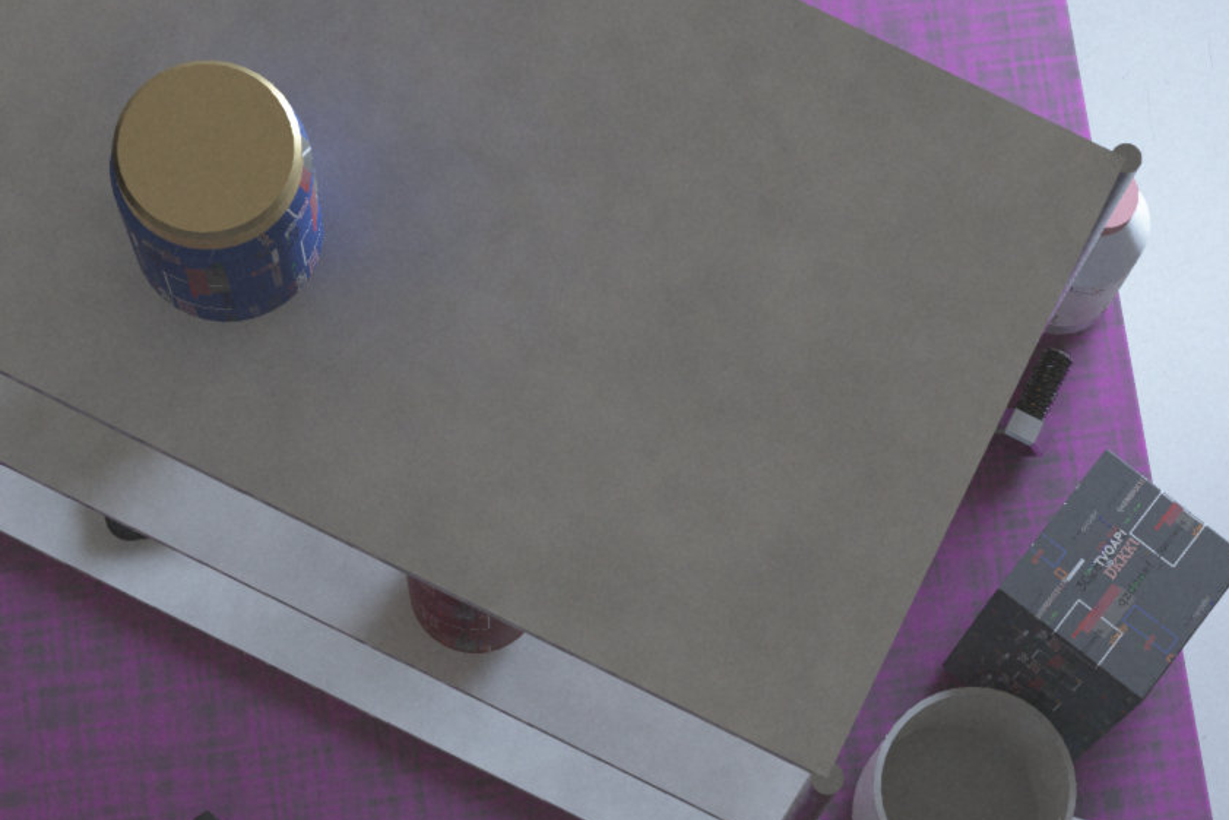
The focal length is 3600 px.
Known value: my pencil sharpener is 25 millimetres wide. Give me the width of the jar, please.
63 millimetres.
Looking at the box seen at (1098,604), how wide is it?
74 millimetres.
